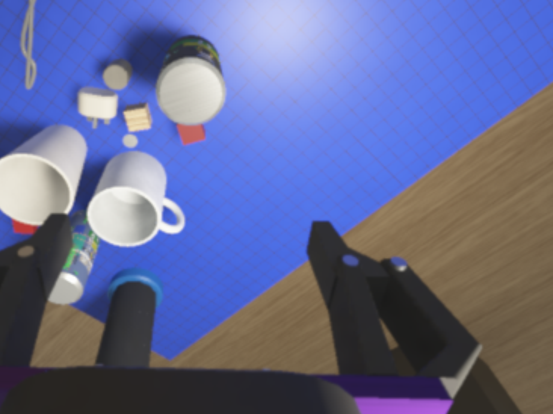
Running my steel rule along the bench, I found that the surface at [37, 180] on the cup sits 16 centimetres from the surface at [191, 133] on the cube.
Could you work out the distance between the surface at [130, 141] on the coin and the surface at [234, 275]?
22.4 centimetres
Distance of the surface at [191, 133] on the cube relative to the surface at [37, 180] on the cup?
16 centimetres, going by the figure you gave.
